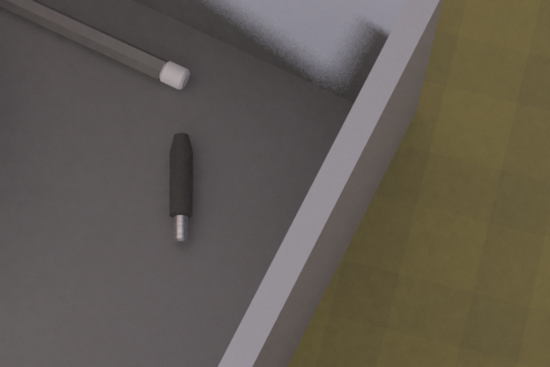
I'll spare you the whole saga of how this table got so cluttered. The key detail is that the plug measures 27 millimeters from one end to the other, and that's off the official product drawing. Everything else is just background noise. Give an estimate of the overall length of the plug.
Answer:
It's 27 millimeters long.
